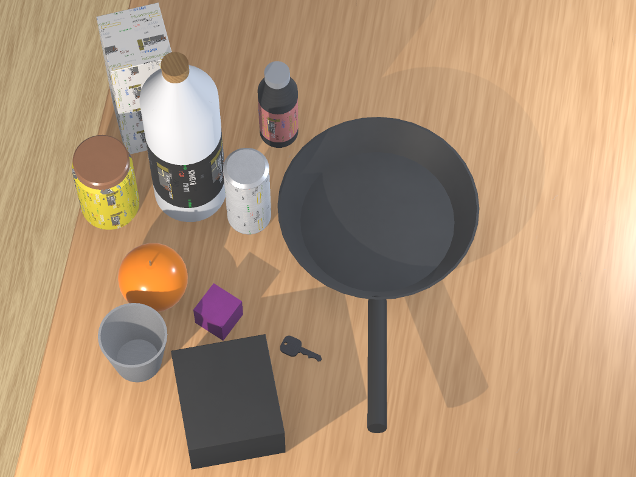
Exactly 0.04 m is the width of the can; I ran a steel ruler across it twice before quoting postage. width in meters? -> 0.04 m, as you mentioned.
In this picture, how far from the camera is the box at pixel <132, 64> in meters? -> 1.81 m.
